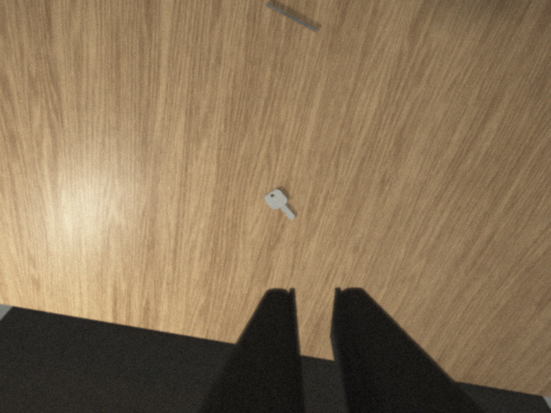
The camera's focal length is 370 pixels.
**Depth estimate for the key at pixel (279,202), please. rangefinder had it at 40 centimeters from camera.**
Based on your figure, 40 centimeters.

